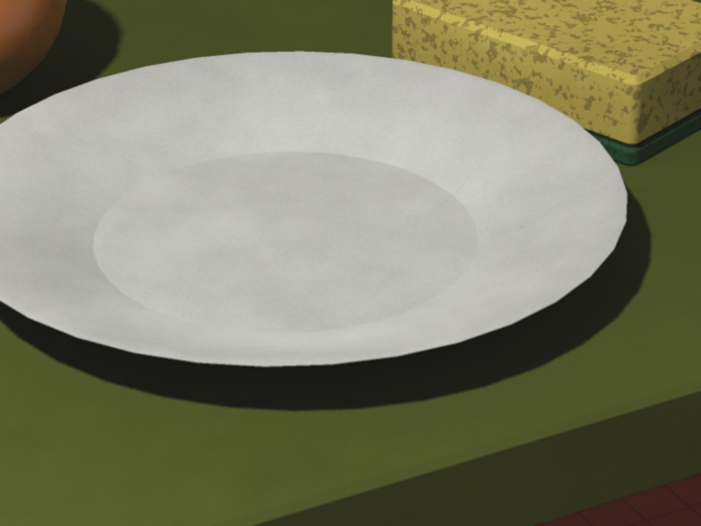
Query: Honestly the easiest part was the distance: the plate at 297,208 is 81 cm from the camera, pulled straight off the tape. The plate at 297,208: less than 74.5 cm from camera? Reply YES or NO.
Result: NO
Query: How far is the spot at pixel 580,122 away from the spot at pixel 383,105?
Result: It comes to 6.8 cm.
